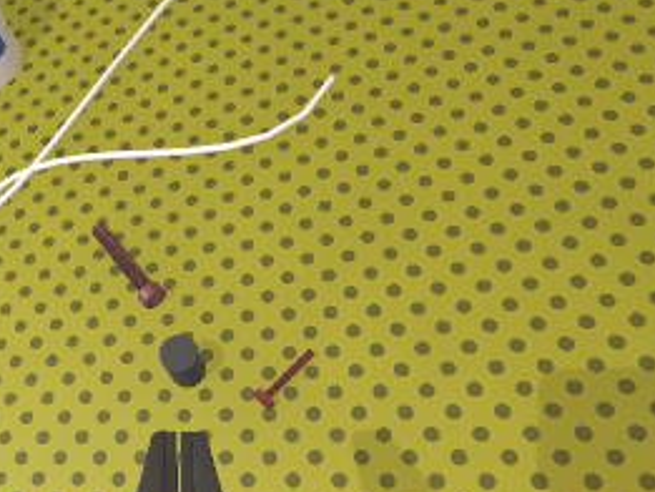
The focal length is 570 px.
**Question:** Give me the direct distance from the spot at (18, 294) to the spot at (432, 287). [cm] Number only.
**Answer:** 19.8

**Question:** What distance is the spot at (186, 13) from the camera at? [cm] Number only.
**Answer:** 35.8

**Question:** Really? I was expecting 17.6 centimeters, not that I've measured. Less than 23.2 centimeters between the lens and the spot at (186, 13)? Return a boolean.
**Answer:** false

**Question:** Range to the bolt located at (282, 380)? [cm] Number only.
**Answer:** 23.9

